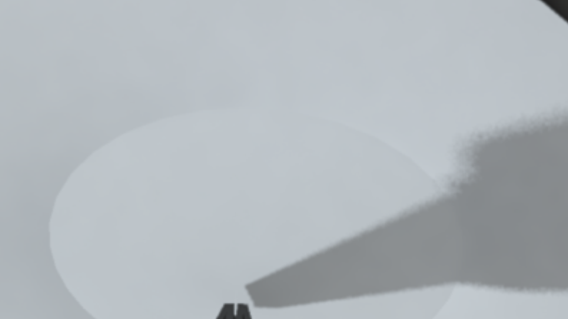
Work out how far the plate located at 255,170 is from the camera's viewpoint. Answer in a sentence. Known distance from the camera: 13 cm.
The camera sees the plate located at 255,170 at a depth of 13 cm.

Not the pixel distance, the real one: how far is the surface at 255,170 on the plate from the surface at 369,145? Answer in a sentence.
Measured point to point, the surface at 255,170 on the plate and the surface at 369,145 are 2.8 cm apart.

